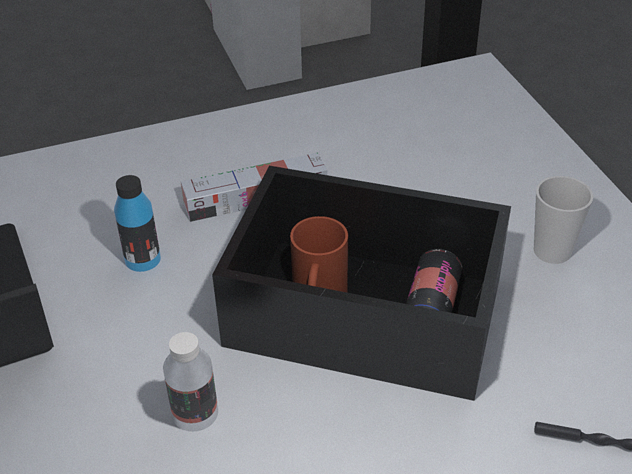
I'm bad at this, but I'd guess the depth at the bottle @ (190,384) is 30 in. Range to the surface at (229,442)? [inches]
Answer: 40
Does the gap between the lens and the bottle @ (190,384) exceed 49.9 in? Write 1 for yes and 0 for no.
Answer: 0
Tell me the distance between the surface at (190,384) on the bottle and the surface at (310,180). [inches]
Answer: 12.3
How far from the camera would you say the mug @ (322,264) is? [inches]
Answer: 43.2
